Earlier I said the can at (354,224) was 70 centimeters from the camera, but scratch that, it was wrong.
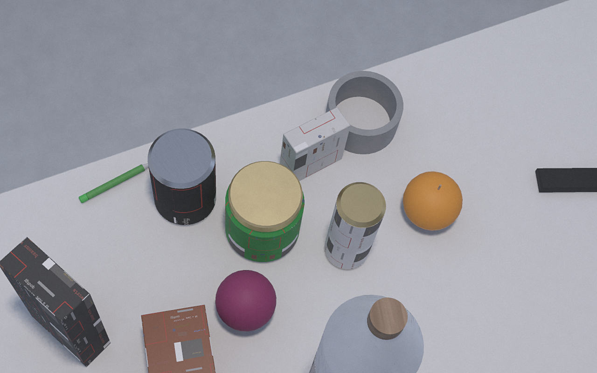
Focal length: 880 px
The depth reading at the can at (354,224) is 92.4 centimeters.
